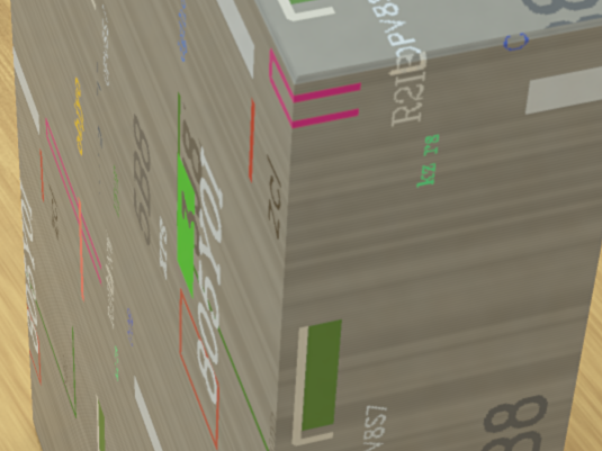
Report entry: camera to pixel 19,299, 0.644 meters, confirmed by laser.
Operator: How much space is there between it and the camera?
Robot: 0.644 meters
